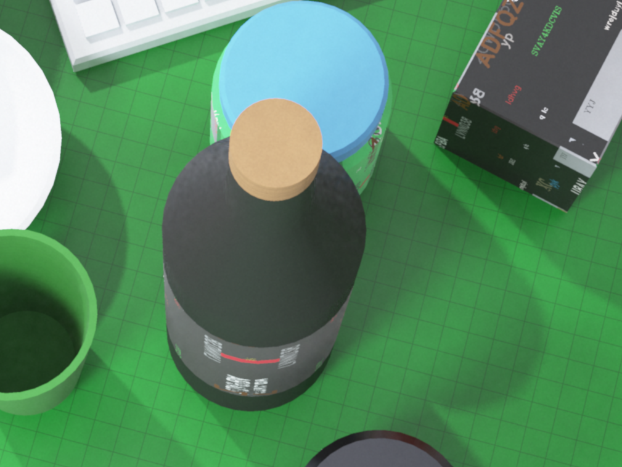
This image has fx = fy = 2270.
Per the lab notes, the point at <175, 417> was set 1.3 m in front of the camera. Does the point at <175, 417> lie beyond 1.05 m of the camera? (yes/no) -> yes
